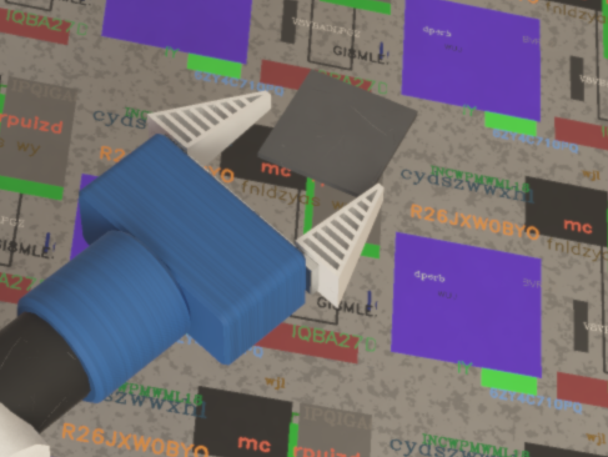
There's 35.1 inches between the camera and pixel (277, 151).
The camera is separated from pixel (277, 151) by 35.1 inches.
